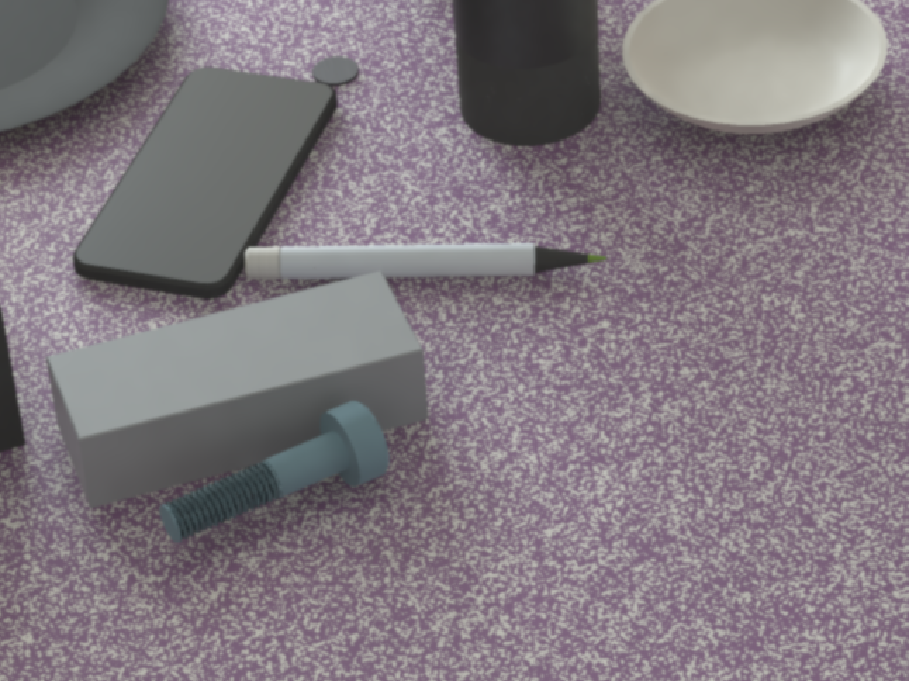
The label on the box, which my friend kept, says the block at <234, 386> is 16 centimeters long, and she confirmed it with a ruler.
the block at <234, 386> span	16 centimeters.
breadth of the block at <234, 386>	7 centimeters.
